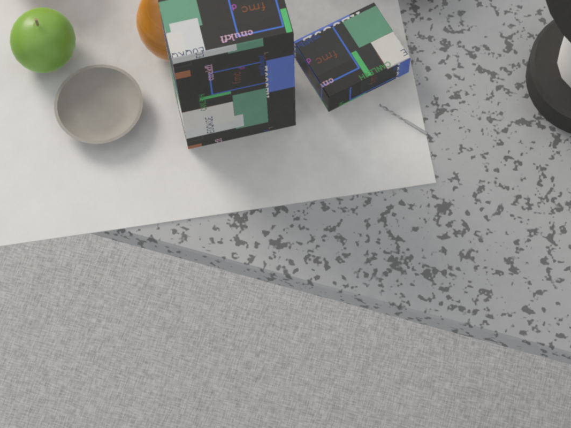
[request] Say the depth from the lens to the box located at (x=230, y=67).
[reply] Its depth is about 1.2 metres.
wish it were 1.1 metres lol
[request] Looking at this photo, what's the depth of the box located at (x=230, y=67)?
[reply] 1.2 metres.
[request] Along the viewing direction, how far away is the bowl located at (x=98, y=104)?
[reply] 1.4 metres from the camera.
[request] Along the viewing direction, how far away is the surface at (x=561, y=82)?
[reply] 1.4 metres, roughly.
